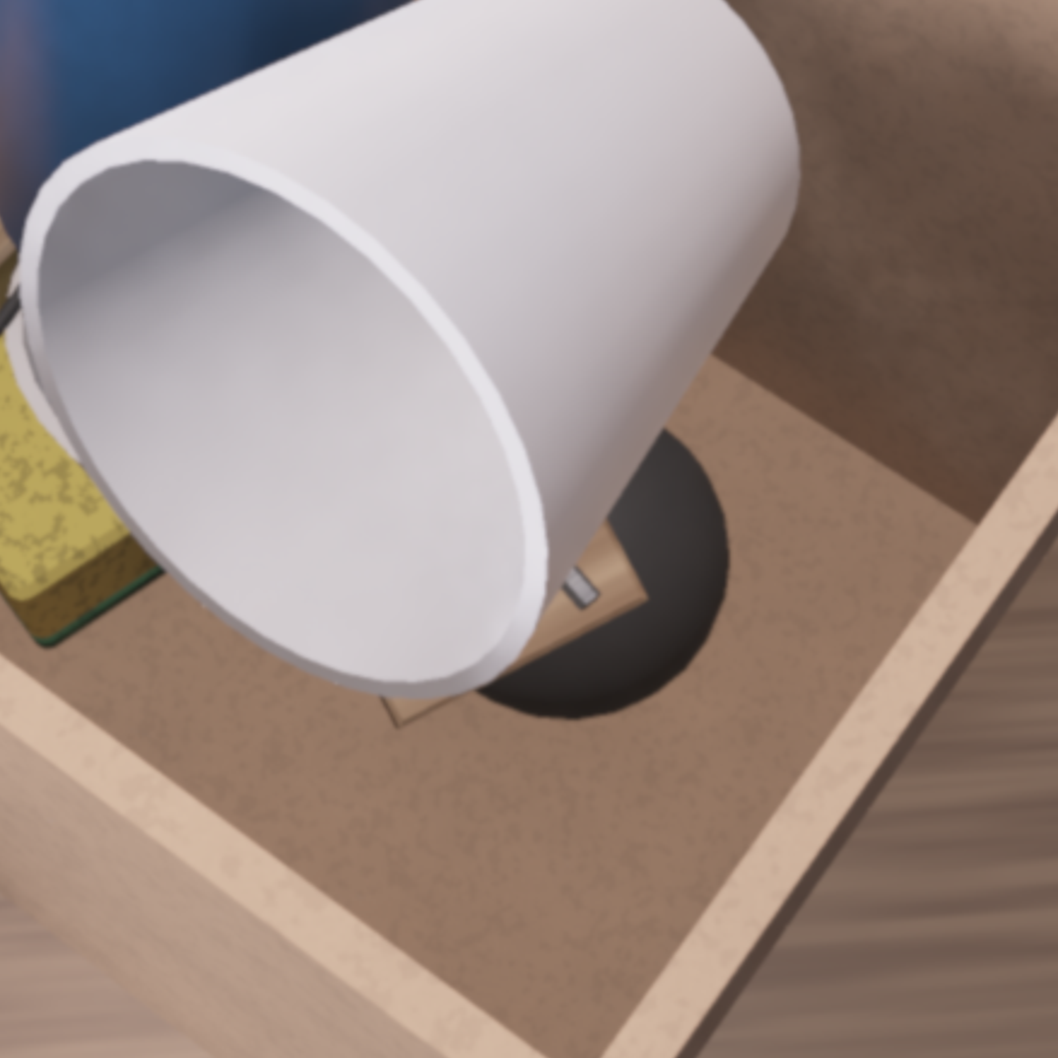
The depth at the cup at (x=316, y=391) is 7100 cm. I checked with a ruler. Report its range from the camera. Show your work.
7100 cm can't be right, so I'll go by the picture.
Physical size ~ 10.8 cm
Endpoints: (105, 496), (796, 188)
Apparent size = sqrt((796 - 105)**2 + (496 - 188)**2) = 757 px
Focal length ~ 2130 px
Depth = focal length * physical size / apparent size = 2130 * 10.8 / 757 = 30.4 cm
